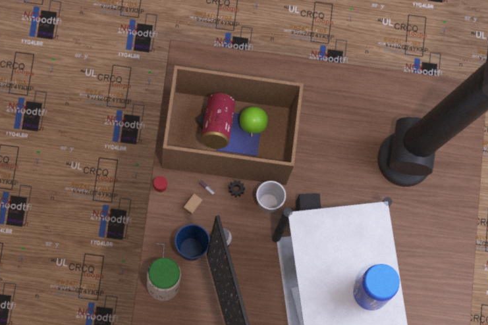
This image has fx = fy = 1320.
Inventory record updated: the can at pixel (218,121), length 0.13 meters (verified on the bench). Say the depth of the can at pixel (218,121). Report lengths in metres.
That's 3 meters.

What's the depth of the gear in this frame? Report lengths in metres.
3.08 meters.

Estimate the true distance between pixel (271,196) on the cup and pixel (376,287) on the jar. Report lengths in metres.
Straight line: 0.52 meters.

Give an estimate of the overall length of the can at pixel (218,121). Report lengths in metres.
The answer is 0.13 meters.

